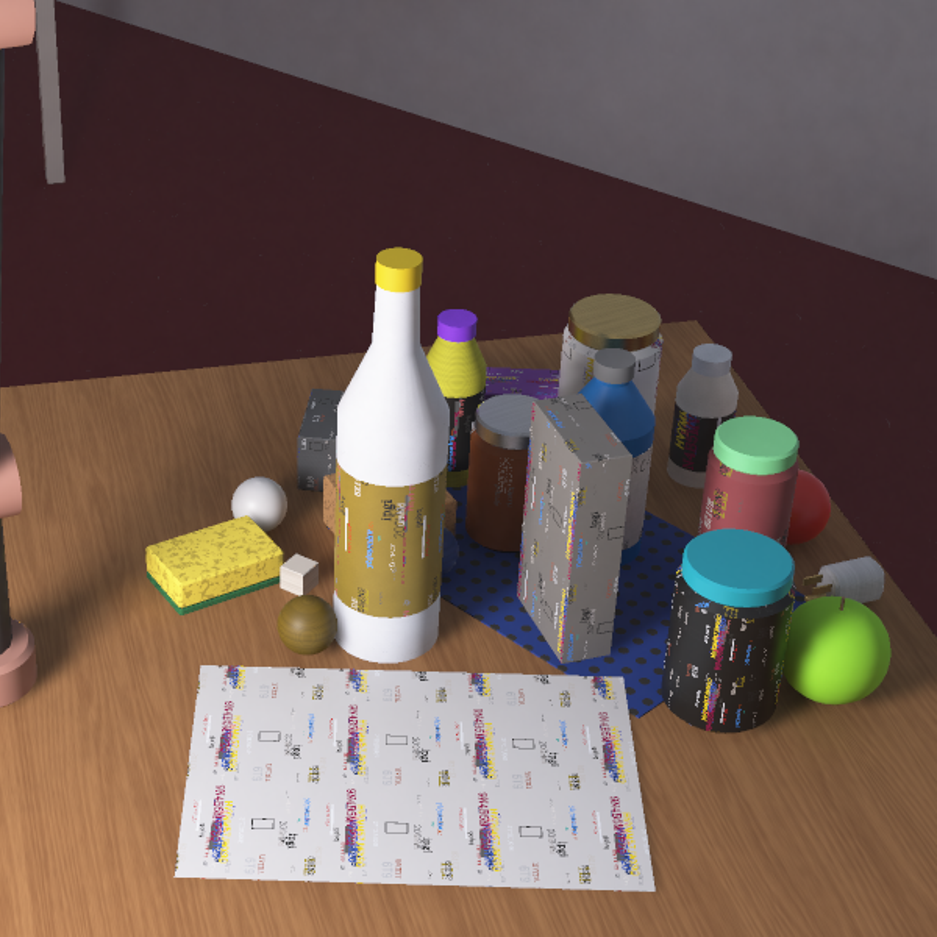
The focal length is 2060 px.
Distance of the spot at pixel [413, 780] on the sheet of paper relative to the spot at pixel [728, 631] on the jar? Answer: about 0.23 m
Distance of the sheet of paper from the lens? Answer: about 1.35 m
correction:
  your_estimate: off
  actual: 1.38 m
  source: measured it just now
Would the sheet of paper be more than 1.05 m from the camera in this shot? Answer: yes
